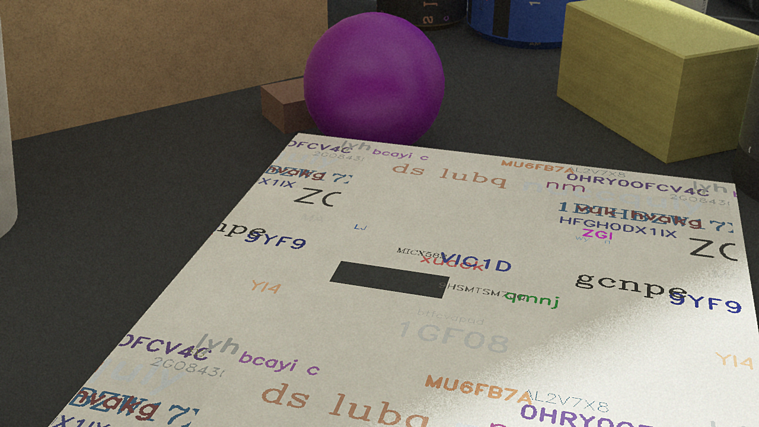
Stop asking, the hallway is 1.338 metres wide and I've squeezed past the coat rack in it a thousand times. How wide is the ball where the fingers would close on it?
0.054 metres
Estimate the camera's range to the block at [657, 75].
0.363 metres
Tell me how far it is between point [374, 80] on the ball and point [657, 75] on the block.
0.115 metres
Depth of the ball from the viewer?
0.339 metres
